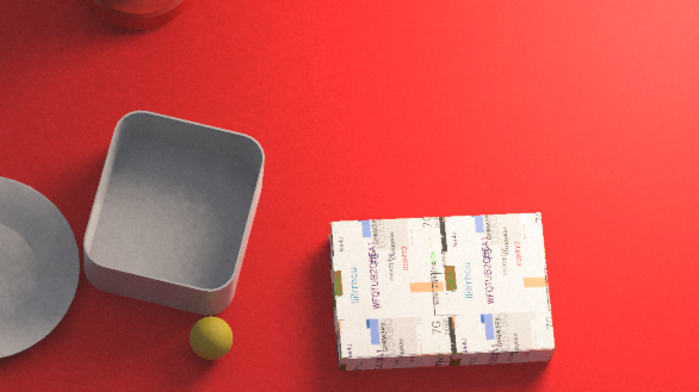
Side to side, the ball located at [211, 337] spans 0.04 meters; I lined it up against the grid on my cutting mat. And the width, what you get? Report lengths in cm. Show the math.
Real size: about 4.0 cm (given)
Answer: 4.0 cm
